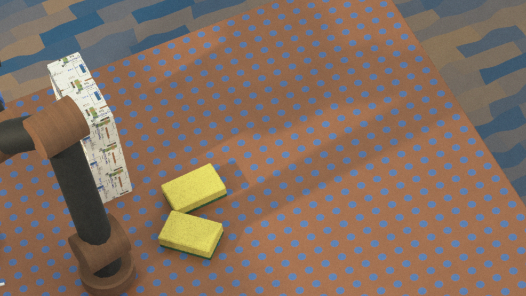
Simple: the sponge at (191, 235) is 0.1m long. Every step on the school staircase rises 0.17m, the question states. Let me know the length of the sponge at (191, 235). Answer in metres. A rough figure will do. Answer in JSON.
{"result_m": 0.1}

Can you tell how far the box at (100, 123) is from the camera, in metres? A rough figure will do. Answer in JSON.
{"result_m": 3.1}

